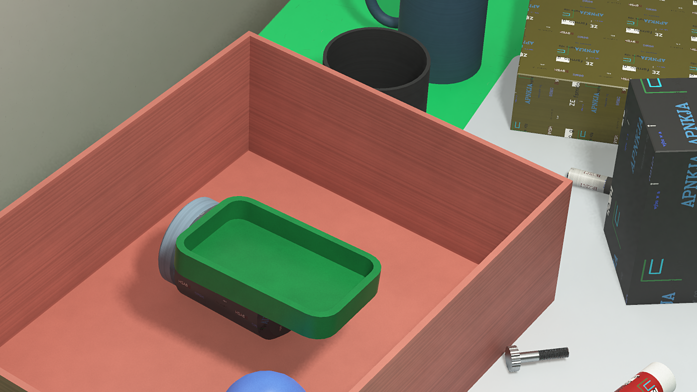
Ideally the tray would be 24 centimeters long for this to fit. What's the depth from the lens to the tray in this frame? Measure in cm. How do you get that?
Actual size: about 13.7 cm
Opposite edges: (193, 224), (362, 307)
Size in the image = sqrt((362 - 193)^2 + (307 - 224)^2) = 188 px
Focal length: about 1900 px
Distance from the camera = focal length * actual size / size in the image = 1900 * 13.7 / 188 = 138.5 cm
